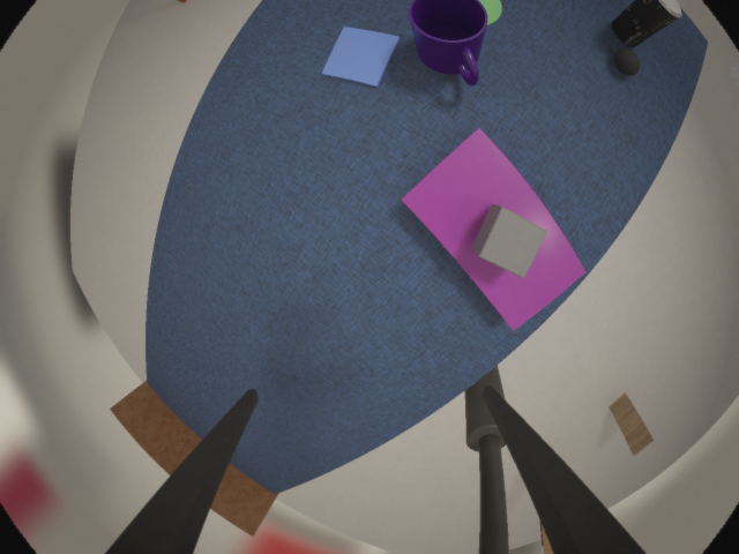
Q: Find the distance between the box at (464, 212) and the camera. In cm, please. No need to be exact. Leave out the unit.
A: 28
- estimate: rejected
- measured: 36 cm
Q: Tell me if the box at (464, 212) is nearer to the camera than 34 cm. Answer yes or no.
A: no
